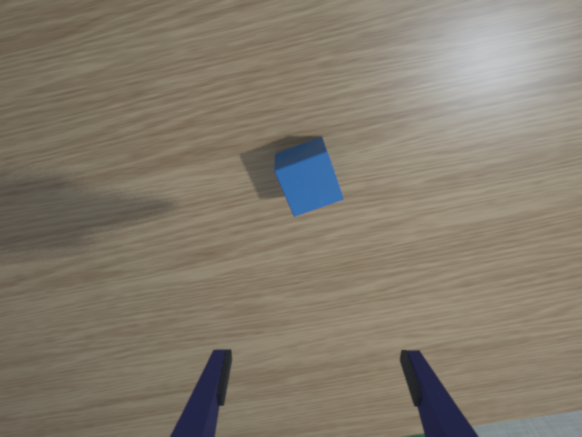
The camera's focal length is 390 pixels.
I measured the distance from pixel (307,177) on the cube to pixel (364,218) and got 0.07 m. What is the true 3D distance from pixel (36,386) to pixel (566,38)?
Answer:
0.48 m
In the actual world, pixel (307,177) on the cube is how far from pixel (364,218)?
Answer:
0.07 m
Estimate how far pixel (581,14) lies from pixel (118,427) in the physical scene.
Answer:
0.49 m
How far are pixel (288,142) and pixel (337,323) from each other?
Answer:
0.16 m
